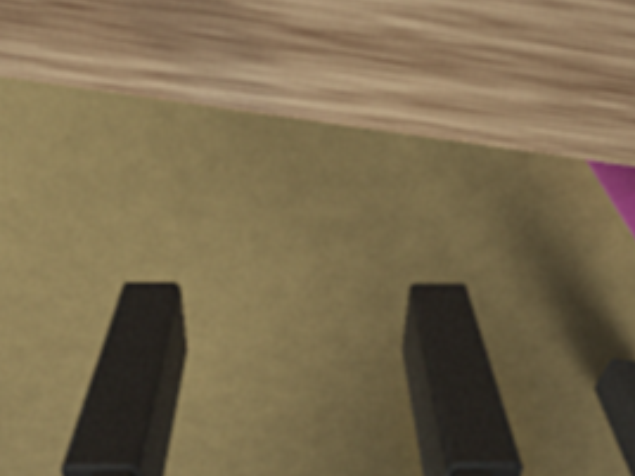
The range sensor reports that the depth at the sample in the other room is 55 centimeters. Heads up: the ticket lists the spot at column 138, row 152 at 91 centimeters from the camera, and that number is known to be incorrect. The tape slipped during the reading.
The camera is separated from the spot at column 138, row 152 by 143 centimeters.
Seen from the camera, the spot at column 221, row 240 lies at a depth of 159 centimeters.
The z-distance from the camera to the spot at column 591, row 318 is 176 centimeters.
